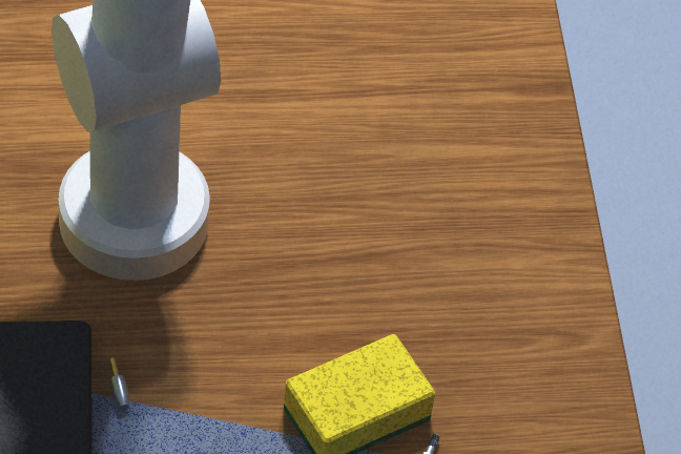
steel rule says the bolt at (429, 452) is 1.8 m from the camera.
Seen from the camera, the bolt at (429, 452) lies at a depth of 1.8 m.
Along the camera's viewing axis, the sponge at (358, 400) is 1.79 m out.
